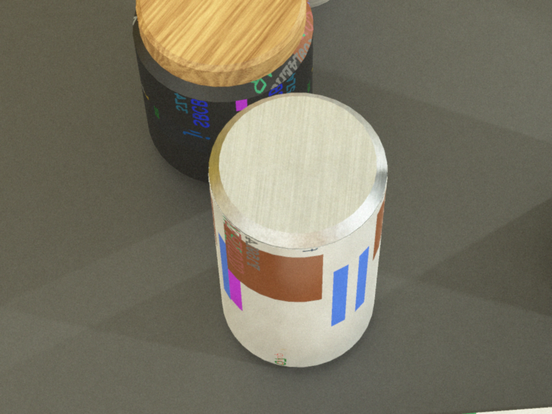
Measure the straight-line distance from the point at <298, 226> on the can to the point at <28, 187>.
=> about 19.2 cm
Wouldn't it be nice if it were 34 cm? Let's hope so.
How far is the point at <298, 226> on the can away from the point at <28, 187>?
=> about 19.2 cm
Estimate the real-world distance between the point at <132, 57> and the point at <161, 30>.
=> about 11.2 cm
